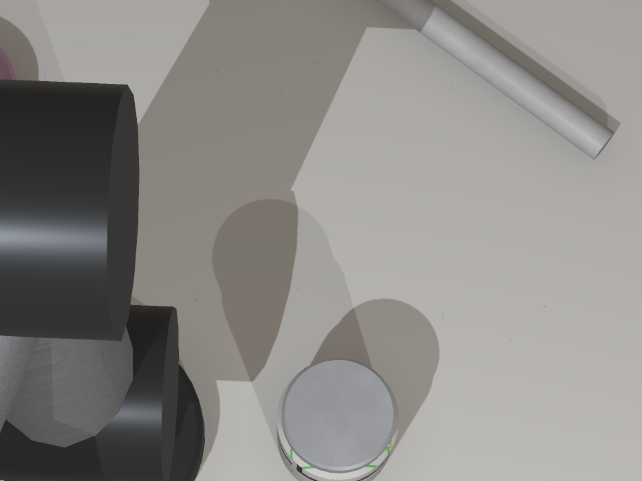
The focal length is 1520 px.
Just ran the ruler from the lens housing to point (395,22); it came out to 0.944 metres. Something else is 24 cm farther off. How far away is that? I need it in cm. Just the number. 118.4
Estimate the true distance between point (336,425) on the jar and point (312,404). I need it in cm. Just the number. 1.7
